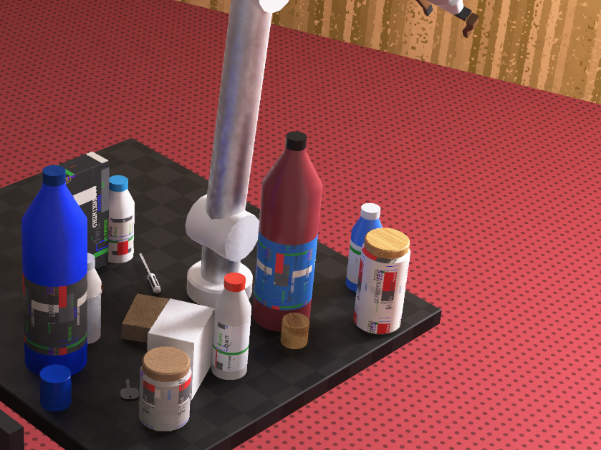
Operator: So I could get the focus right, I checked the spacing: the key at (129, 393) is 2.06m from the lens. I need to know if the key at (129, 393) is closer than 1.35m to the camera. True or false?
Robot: false
